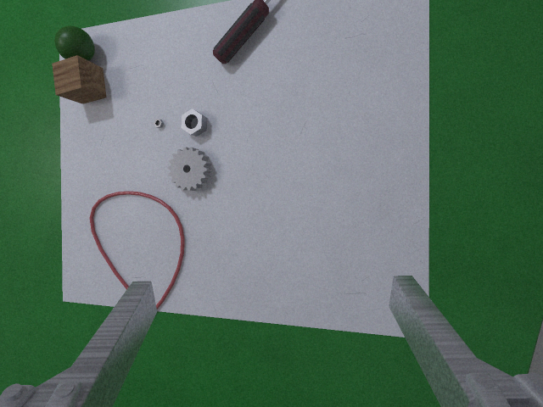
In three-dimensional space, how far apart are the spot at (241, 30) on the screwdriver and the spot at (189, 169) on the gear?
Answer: 162 mm
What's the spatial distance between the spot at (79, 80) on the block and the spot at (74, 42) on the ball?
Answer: 47 mm
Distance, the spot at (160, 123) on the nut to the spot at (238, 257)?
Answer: 186 mm
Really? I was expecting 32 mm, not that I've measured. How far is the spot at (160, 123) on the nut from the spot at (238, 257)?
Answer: 186 mm
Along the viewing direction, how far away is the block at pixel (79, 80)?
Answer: 377 mm
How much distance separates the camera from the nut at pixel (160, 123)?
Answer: 387 mm
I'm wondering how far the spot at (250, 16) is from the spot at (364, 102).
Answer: 150 mm
